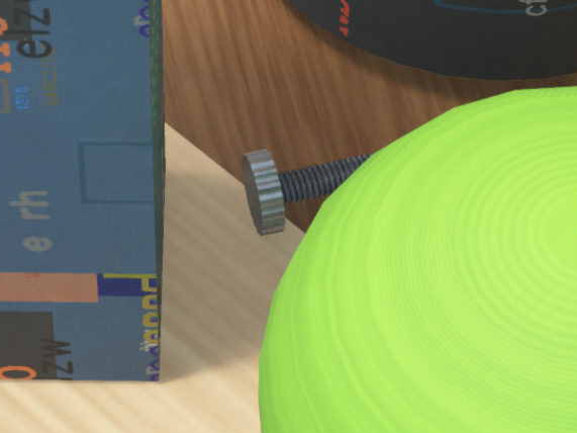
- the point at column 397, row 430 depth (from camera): 0.407 meters
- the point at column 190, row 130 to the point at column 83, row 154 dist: 0.072 meters
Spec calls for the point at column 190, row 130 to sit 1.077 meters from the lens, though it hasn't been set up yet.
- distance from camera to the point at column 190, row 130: 0.507 meters
